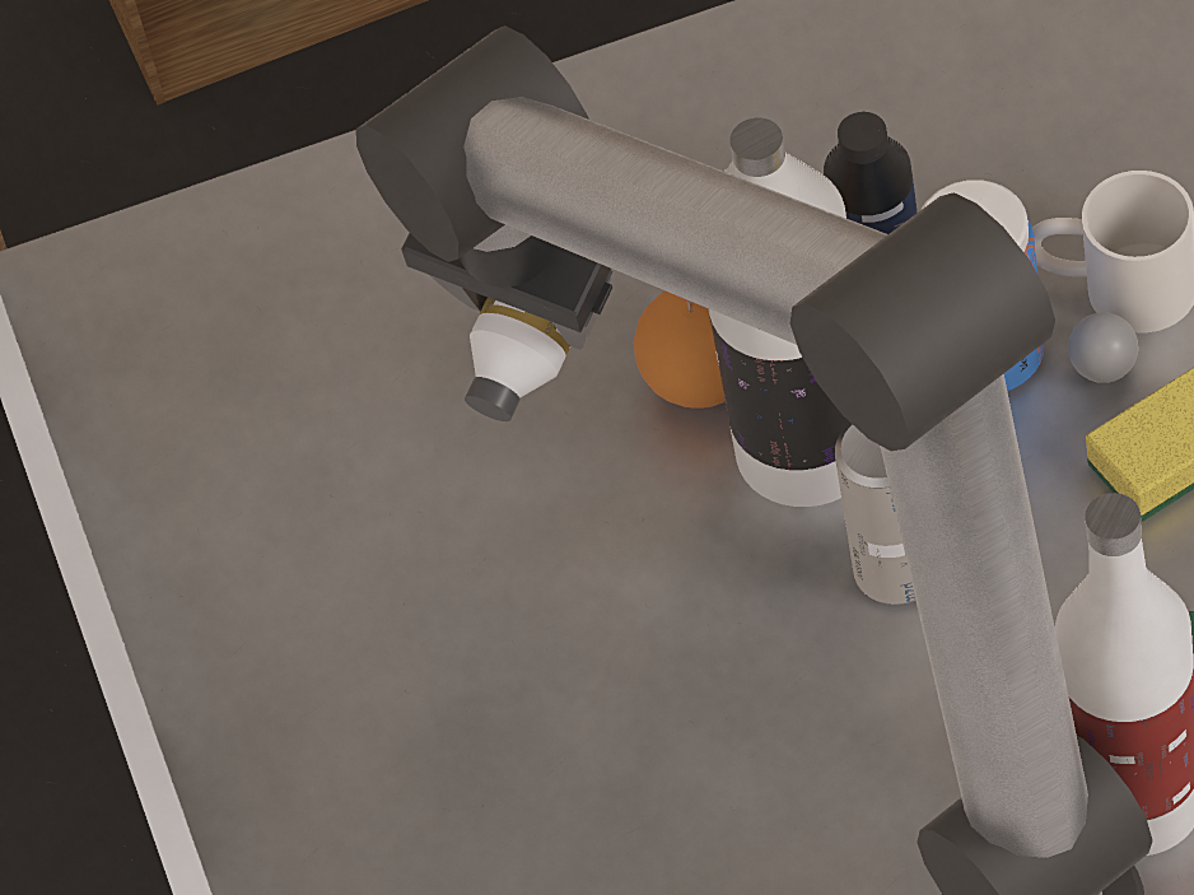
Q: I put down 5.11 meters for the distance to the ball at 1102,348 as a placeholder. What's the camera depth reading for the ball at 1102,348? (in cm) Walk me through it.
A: Physical size ≈ 4.2 cm
Opposite edges: (1078, 372), (1127, 323)
Size in the image = √((1127 − 1078)² + (372 − 323)²) = 69 px
Focal length ≈ 5740 px
Distance = focal length × physical size / size in the image = 5740 × 4.2 / 69 = 349.4 cm
